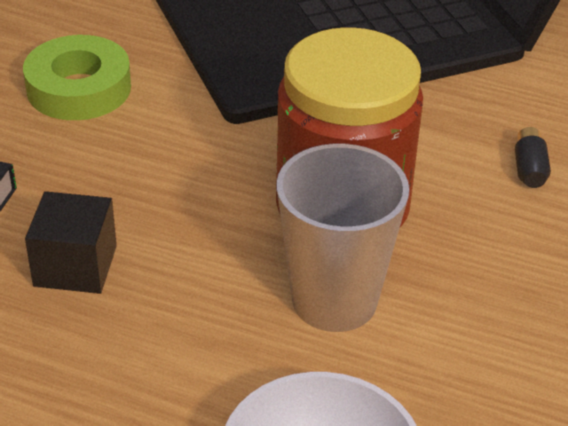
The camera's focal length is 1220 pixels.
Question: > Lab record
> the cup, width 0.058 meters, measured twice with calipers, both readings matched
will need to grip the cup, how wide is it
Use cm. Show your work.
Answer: Actual size = 5.8 cm (as stated)
Answer: 5.8 cm
